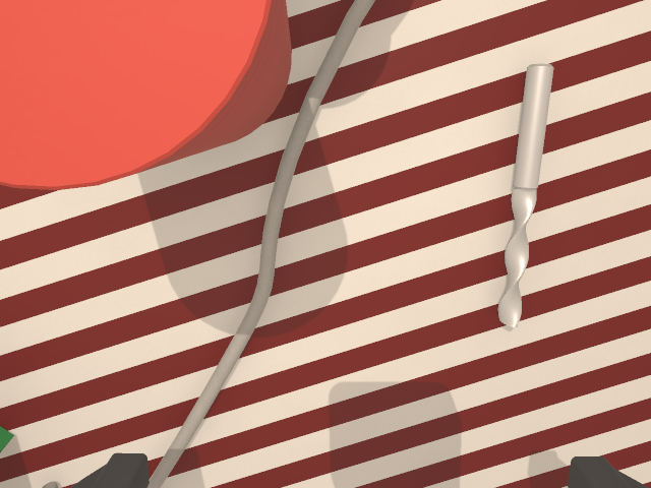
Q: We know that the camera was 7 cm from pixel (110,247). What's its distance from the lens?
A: 7 cm.
